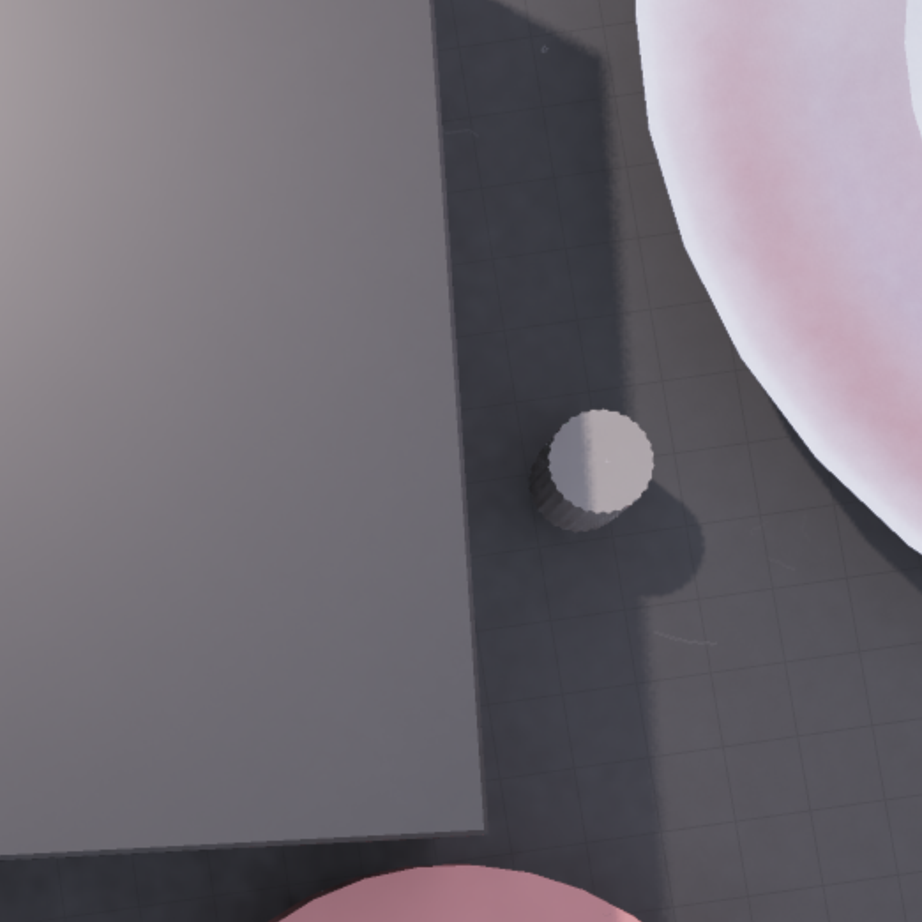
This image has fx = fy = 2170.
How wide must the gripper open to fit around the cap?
About 2.4 cm
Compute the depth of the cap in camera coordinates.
About 39 cm
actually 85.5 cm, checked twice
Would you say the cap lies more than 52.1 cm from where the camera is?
Yep
